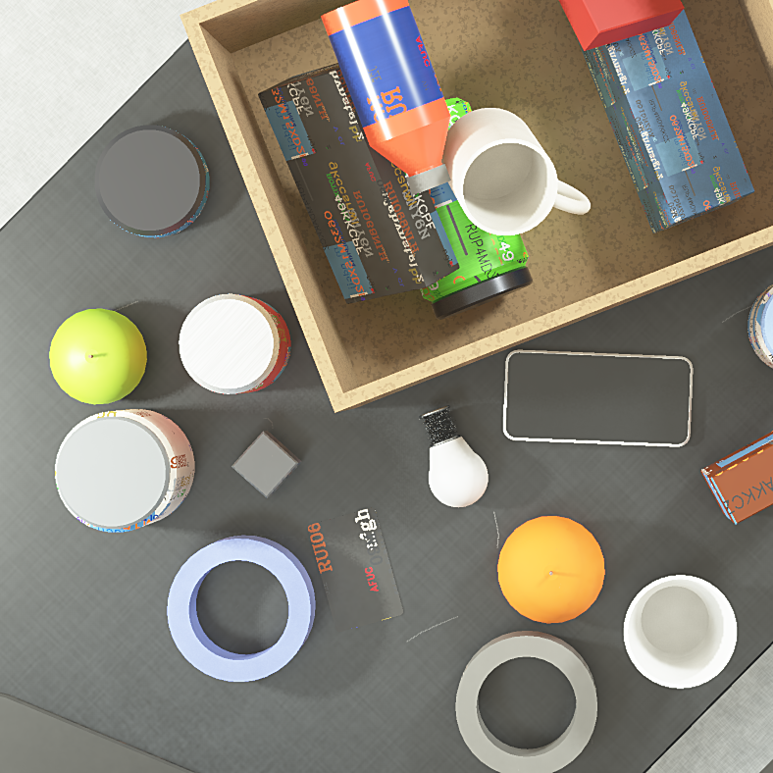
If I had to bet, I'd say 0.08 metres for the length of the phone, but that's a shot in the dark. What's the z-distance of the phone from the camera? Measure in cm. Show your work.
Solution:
True size ≈ 14.3 cm
Edges: (504, 394), (690, 402)
Size in pixels = sqrt((690 - 504)^2 + (402 - 394)^2) = 186 px
Focal length ≈ 3190 px
Depth = focal length * true size / size in pixels = 3190 * 14.3 / 186 = 245.3 cm
